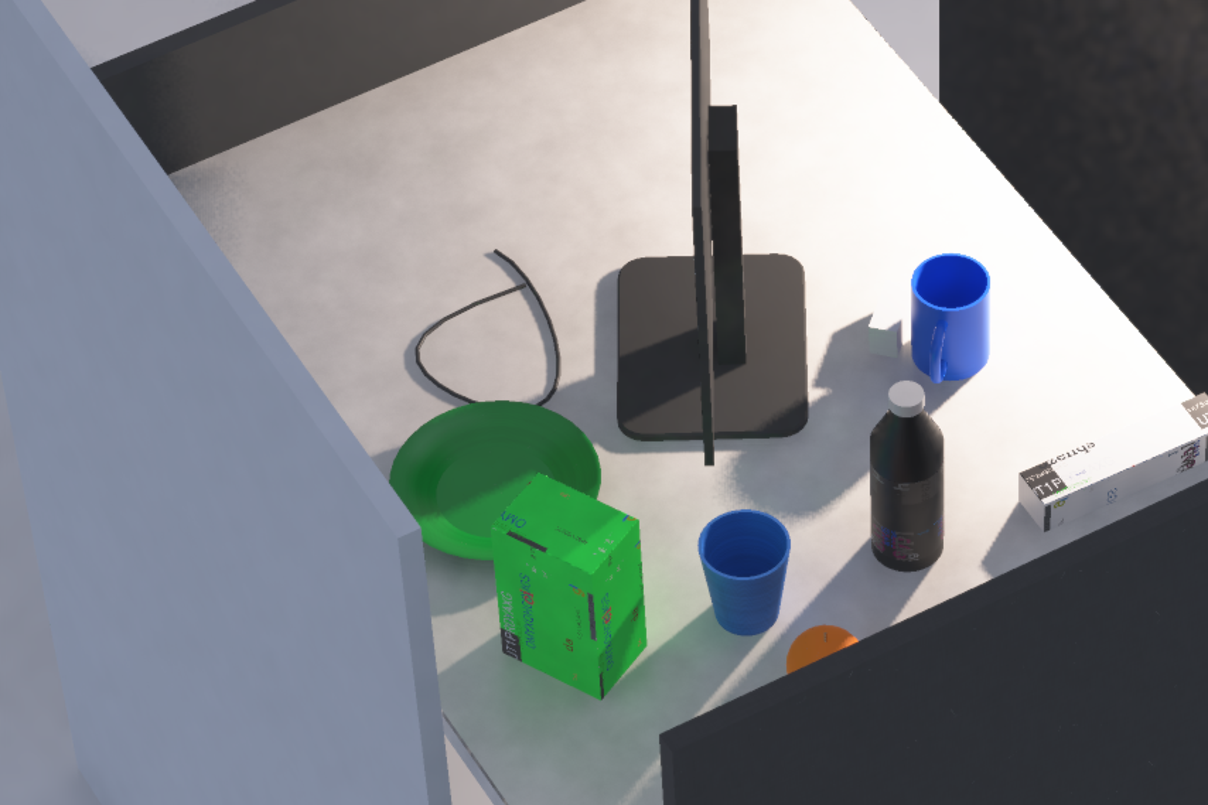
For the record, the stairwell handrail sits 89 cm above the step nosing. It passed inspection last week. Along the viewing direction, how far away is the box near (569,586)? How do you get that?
Actual size ≈ 12.3 cm
Opposite edges: (497, 591), (643, 581)
Apparent size = √((643 − 497)² + (591 − 581)²) = 146 px
Focal length ≈ 5360 px
Distance from the camera = focal length × actual size ÷ apparent size = 5360 × 12.3 ÷ 146 = 451.6 cm
